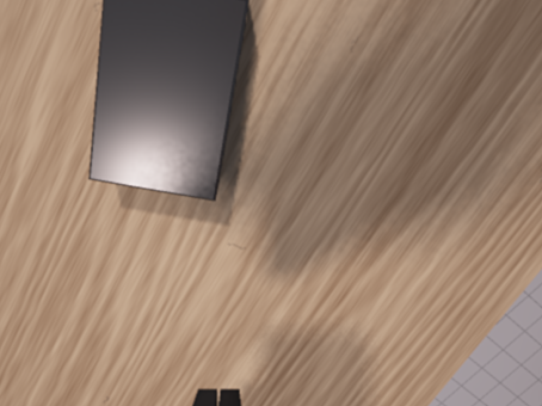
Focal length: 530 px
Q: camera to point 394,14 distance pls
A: Relative to the camera, point 394,14 sits at a depth of 172mm.
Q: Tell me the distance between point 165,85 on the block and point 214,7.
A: The 3D distance between point 165,85 on the block and point 214,7 comes to 25mm.
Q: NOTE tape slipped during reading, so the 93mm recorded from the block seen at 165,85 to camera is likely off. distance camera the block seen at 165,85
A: The camera is separated from the block seen at 165,85 by 150mm.
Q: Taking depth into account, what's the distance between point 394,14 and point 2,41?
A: Measured in 3D, the distance from point 394,14 to point 2,41 is 125mm.
